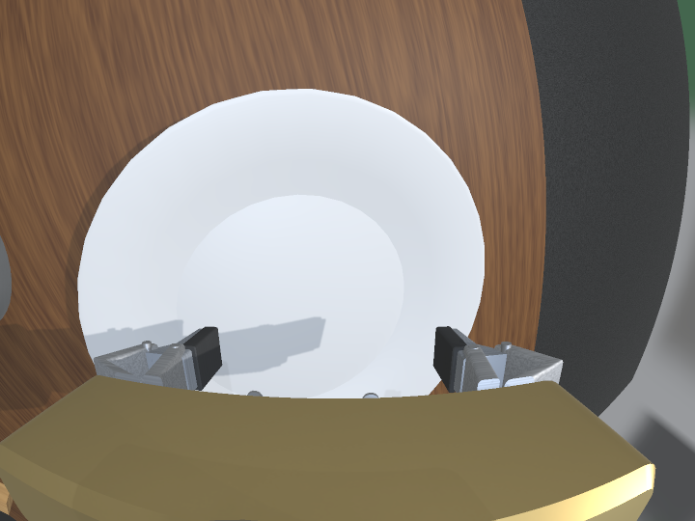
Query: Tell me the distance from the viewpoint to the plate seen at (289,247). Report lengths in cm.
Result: 18.3 centimeters.
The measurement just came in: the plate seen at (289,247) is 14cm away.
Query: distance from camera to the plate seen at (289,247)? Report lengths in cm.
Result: 14 centimeters.
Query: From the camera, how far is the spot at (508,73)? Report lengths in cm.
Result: 14.9 centimeters.
